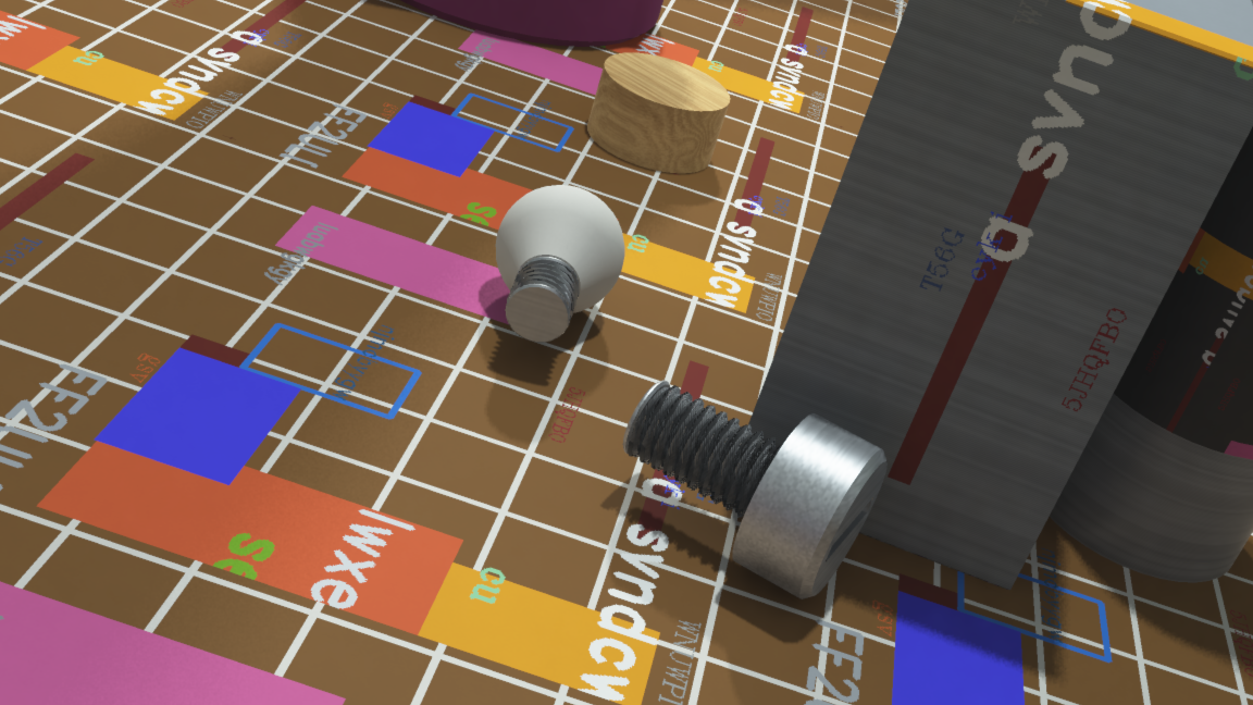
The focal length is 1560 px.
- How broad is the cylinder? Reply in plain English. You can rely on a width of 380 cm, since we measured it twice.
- Roughly 4.3 cm. The 380 cm figure must have the wrong number or unit.
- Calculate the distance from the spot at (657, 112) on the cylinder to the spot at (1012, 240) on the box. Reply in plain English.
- Looks like 20.6 cm.
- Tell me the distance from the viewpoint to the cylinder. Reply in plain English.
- 51.7 cm.
